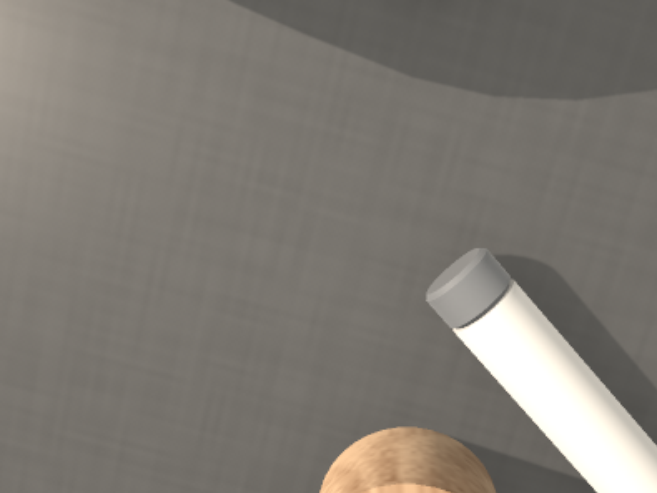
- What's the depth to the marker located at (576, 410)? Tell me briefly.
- It's about 4.2 inches away.
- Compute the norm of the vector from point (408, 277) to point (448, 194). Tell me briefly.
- About 0.7 inches apart.
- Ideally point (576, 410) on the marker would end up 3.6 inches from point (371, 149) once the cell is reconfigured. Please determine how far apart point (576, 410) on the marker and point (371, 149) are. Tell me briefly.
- Roughly 2.5 inches in a straight line.
